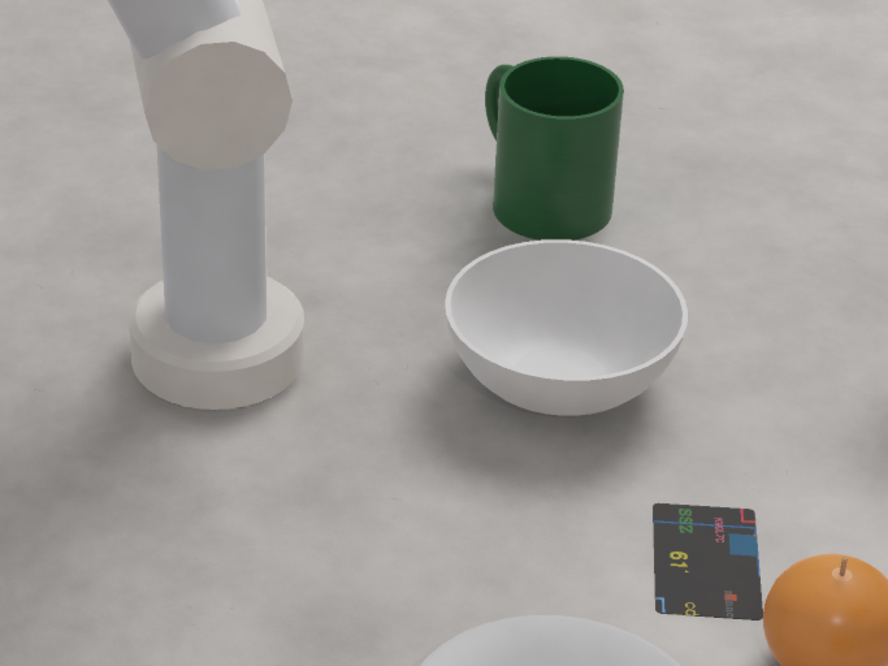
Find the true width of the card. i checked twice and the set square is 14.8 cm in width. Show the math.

Depth ~ 120.0 cm
Endpoints: (654, 561), (758, 561)
Apparent size = 758 - 654 = 104 px
Focal length ~ 2300 px
Actual size = depth * apparent size / focal length = 120.0 * 104 / 2300 = 5.4 cm
